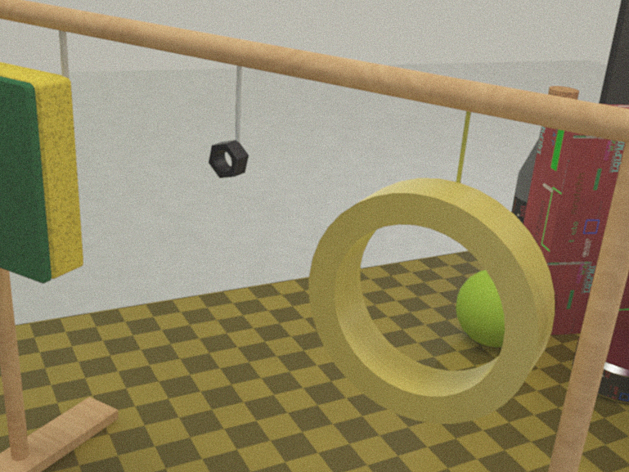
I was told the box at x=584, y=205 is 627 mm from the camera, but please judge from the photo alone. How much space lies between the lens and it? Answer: About 728 mm from the camera.
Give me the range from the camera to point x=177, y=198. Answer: Approximately 2964 mm.
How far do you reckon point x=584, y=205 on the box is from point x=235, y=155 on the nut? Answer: Just about 470 mm.
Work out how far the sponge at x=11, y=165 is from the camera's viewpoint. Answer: I'd say 412 mm.
